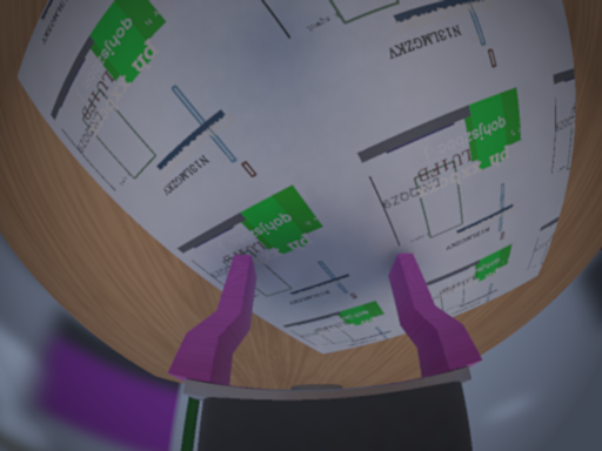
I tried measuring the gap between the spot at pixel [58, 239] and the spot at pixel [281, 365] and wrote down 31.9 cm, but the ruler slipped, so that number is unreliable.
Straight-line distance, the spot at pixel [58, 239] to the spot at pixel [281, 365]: 25 cm.
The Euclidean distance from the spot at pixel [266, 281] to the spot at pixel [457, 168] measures 10.4 cm.
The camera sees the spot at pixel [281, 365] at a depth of 23.9 cm.
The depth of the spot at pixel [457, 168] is 7.5 cm.
